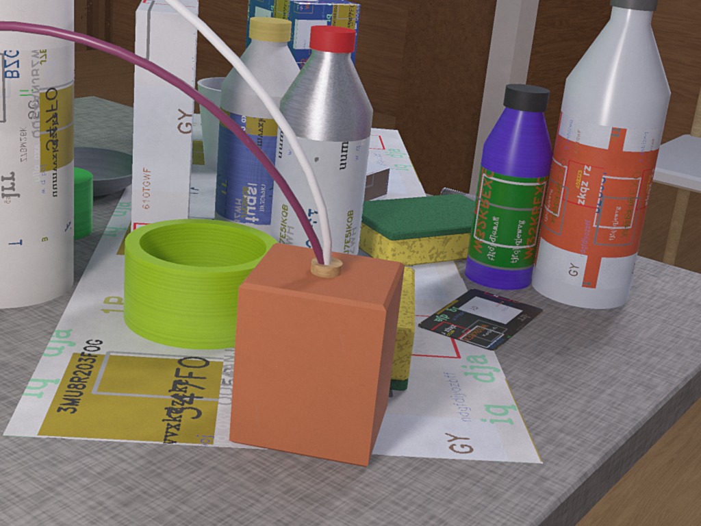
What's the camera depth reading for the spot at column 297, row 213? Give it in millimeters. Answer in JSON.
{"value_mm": 466}
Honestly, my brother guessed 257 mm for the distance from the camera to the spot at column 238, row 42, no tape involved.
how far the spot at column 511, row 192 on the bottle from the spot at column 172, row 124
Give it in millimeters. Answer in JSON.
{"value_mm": 233}
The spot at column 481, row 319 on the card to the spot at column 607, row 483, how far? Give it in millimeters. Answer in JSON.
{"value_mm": 162}
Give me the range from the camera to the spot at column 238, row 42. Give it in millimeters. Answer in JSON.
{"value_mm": 4821}
